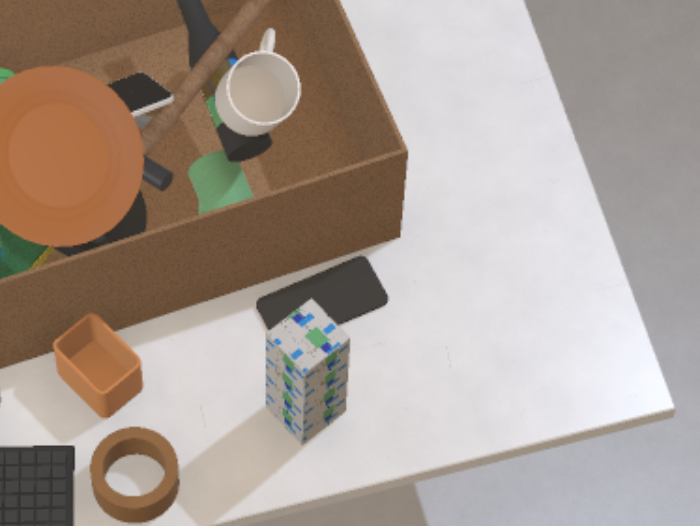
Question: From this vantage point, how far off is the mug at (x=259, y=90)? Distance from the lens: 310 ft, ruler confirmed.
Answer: That 310 ft doesn't fit this picture. I'd estimate 11.4 ft.

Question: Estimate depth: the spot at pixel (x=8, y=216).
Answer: Depth: 11.2 ft.

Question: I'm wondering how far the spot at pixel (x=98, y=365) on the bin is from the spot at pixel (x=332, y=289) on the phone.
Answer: Around 1 ft.

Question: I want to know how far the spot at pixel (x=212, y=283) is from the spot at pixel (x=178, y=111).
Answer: approx 0.7 ft

